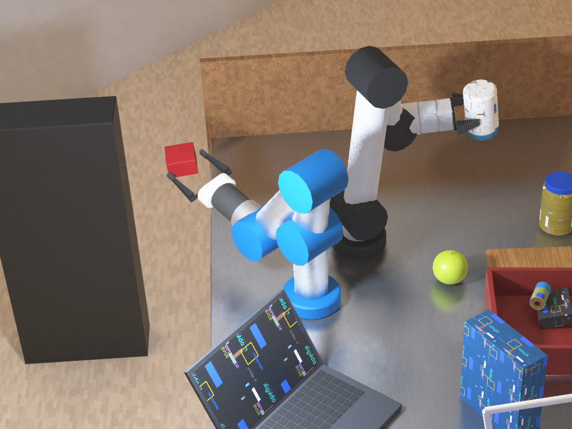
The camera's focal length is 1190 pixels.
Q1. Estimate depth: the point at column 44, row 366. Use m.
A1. ~3.52 meters

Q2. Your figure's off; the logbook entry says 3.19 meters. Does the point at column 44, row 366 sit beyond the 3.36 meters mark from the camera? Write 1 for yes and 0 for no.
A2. 0

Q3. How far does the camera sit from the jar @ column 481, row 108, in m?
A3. ~2.45 meters

